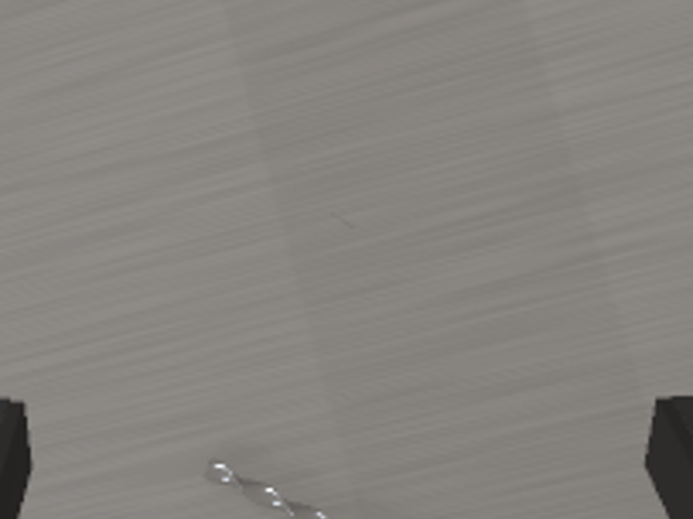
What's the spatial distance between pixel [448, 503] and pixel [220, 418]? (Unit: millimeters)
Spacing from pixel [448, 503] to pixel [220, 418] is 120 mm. I get 120 mm.
